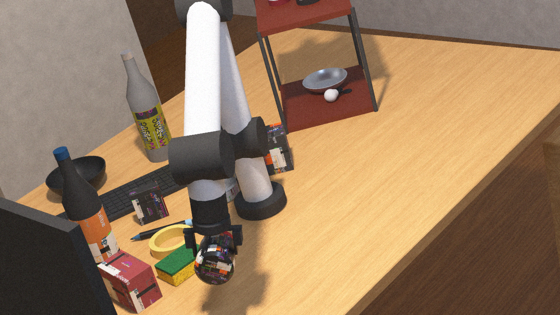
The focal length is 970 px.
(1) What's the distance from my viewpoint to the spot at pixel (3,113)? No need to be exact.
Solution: 358 centimeters
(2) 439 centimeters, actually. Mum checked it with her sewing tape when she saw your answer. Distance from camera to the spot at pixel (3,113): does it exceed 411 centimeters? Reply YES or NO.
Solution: YES
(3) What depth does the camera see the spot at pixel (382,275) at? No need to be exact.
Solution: 226 centimeters
